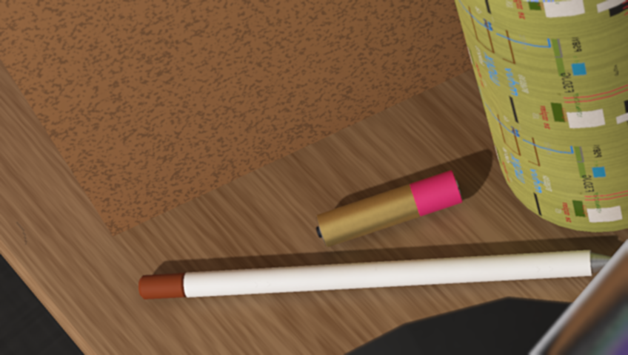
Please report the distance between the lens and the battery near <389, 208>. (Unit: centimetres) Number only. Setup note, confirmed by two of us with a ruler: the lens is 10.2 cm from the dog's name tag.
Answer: 63.5
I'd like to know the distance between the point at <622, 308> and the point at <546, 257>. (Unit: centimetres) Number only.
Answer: 29.4
